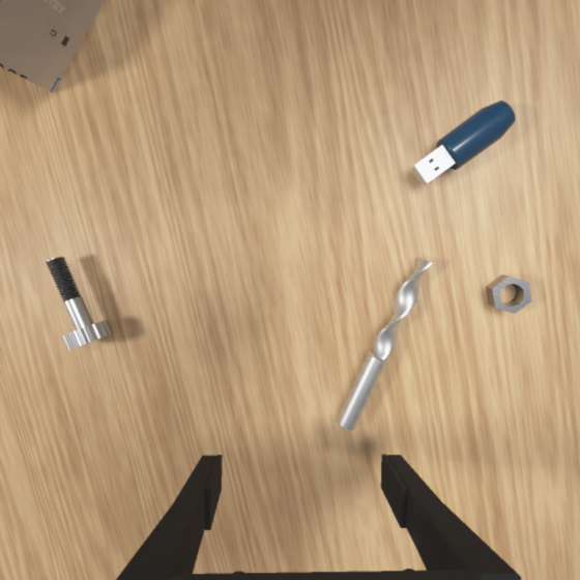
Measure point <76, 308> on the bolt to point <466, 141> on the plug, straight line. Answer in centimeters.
About 17.3 cm apart.
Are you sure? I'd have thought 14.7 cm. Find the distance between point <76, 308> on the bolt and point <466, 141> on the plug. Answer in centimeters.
They're about 17.3 cm apart.
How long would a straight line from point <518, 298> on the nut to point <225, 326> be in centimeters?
I'd say 12.1 cm.
